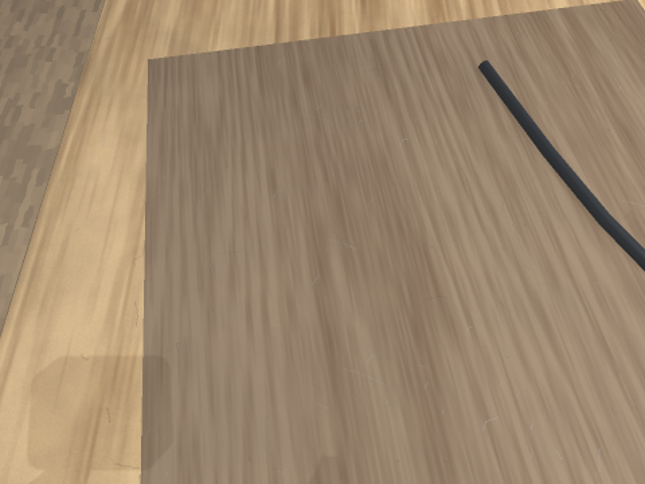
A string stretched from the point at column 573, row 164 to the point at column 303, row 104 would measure 15 cm.
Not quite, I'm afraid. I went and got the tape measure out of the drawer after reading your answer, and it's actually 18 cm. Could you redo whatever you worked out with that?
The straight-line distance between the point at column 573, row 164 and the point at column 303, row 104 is 18 cm.
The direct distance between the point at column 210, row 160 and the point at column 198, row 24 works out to 14 cm.
